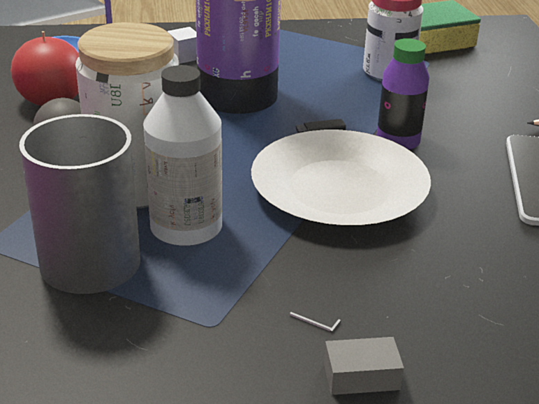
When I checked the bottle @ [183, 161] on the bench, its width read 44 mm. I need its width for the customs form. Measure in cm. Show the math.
Actual span ≈ 4.4 cm (from the question)
No estimate is needed, so the answer is 4.4 cm.
